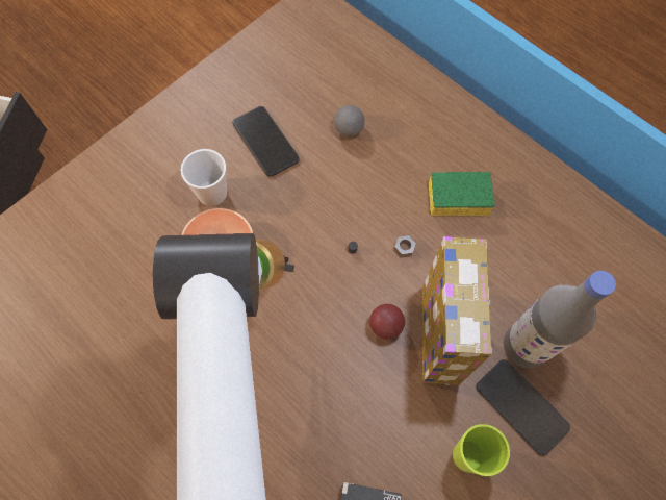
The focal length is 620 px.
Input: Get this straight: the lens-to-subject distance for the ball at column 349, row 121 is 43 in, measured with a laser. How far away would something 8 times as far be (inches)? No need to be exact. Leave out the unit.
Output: 344
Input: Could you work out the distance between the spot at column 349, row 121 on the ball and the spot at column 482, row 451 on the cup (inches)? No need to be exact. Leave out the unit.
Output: 23
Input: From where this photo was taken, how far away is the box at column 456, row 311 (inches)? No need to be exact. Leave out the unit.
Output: 31
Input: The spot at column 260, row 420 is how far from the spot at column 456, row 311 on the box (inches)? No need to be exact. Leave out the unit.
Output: 14
